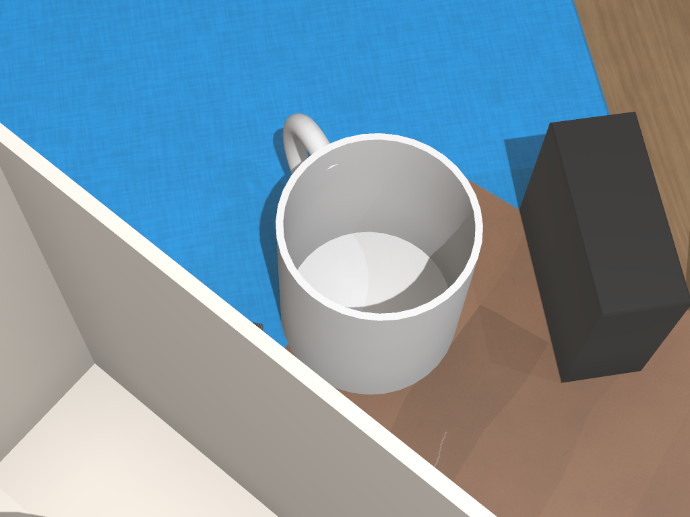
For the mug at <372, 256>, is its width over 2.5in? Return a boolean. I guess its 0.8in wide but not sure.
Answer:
true
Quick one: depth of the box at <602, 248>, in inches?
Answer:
Maybe 20.1in.
